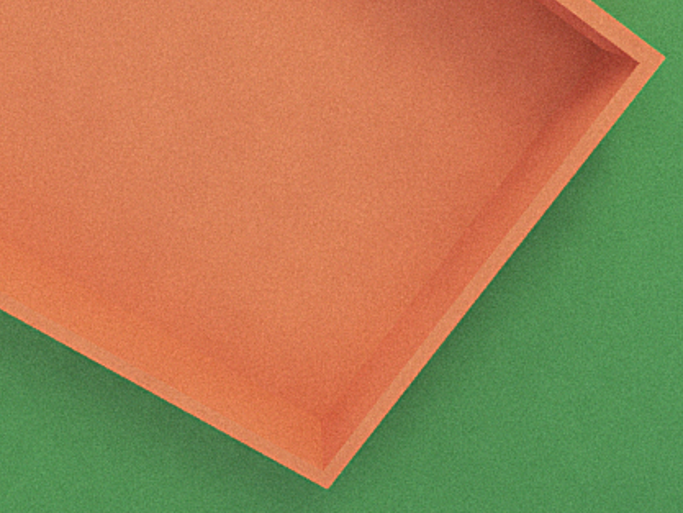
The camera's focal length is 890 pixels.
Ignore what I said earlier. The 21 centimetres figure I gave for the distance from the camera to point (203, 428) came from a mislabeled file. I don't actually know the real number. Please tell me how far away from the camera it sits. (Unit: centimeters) 29.5 centimetres
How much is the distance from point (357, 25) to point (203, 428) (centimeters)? 13.8 centimetres
